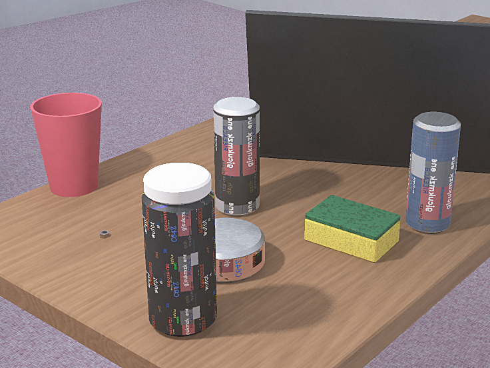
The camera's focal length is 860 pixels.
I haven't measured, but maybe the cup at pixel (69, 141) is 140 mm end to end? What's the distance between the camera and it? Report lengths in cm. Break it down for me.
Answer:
Physical size ≈ 13.0 cm
Edges: (66, 93), (66, 197)
Size in pixels = 197 - 93 = 104 px
Distance from the camera = focal length × physical size / size in pixels = 860 × 13.0 / 104 = 107.5 cm
